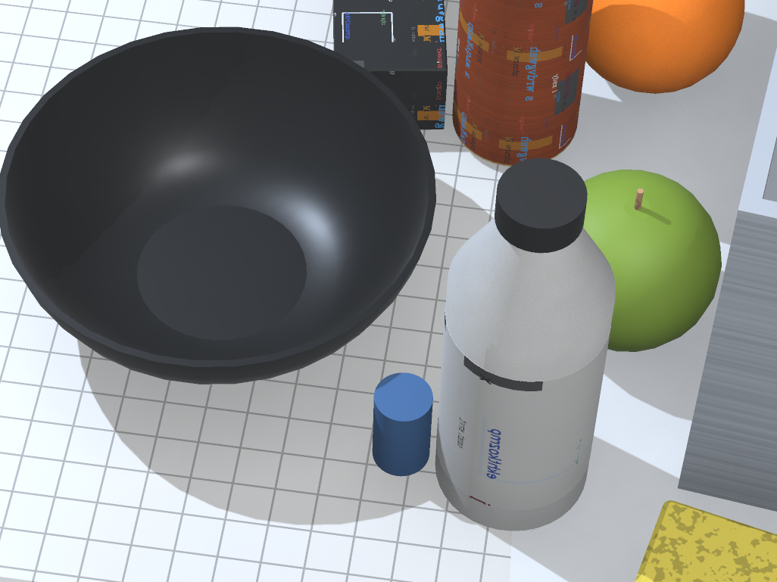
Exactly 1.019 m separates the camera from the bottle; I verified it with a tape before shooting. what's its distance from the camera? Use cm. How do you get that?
Distance from the camera ≈ 101.9 cm, as given
So the depth is 101.9 cm.
